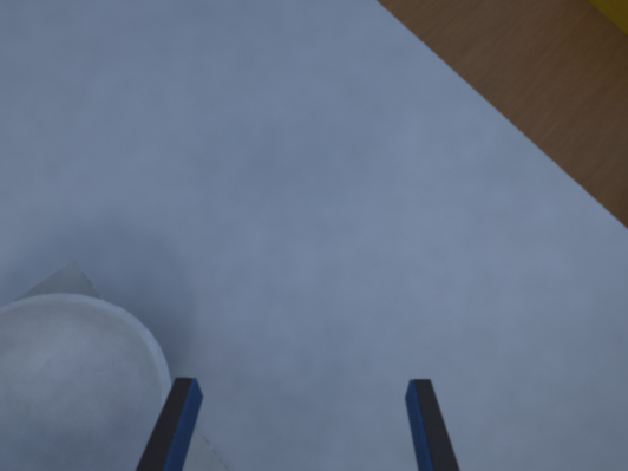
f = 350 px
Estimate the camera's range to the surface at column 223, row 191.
about 0.246 meters
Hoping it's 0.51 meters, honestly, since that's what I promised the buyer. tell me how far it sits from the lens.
about 0.246 meters
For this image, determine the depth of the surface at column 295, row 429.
about 0.221 meters
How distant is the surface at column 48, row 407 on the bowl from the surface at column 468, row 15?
about 1.39 meters
